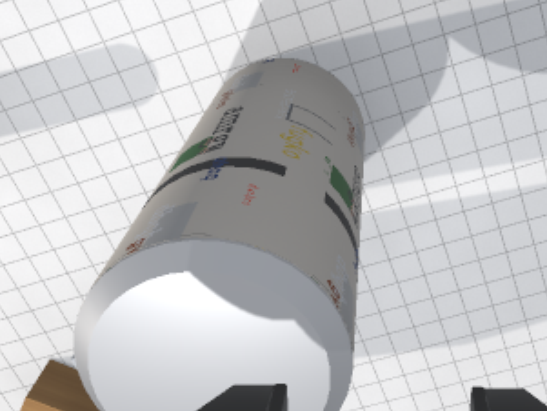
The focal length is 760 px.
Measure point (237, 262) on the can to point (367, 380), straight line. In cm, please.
About 18.7 cm

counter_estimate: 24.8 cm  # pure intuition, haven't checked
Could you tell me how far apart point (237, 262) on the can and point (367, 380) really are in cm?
About 18.7 cm

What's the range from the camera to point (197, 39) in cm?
About 25.5 cm

